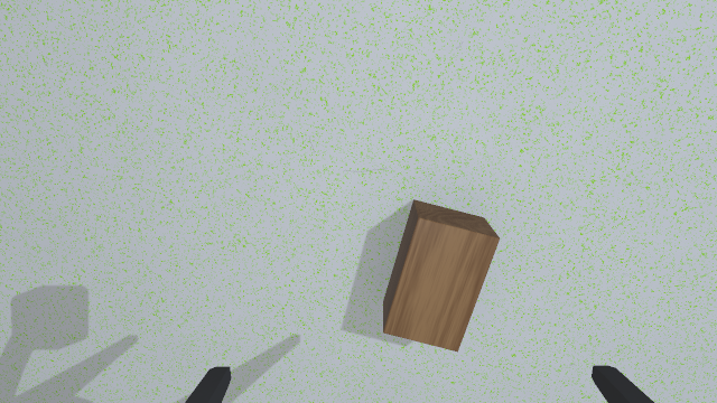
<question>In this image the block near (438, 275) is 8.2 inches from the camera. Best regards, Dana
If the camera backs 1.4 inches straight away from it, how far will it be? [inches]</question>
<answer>That would be 9.6 inches.</answer>
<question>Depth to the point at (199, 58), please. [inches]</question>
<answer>8.7 inches.</answer>
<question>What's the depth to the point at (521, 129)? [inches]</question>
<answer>8.6 inches.</answer>
